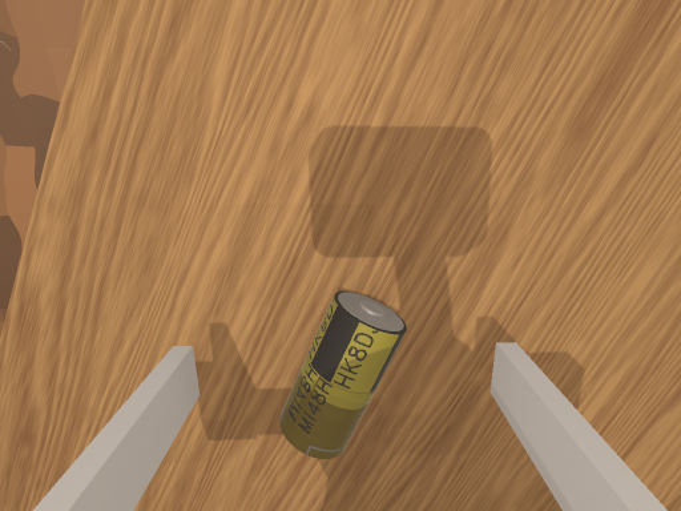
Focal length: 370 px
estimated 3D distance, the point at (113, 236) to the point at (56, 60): 5 centimetres
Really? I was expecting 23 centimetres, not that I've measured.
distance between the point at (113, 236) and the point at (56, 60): 5 centimetres
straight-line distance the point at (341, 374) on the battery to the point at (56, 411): 11 centimetres
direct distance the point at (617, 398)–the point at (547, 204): 9 centimetres
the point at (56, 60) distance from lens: 11 centimetres
